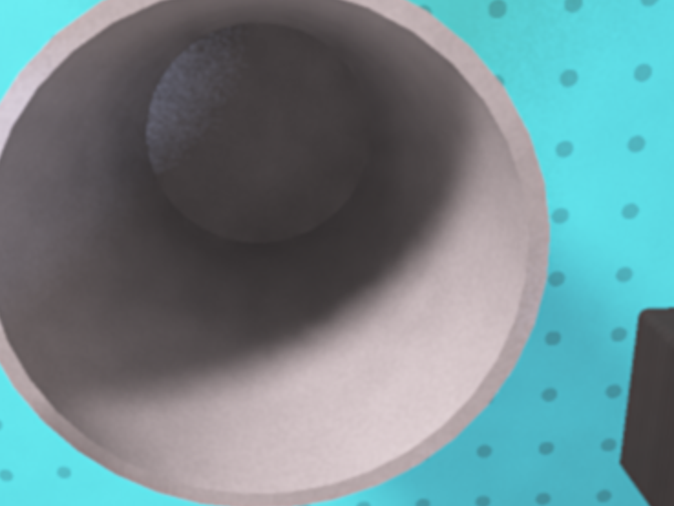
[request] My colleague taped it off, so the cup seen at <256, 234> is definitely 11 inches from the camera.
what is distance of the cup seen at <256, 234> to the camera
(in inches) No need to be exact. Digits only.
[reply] 11
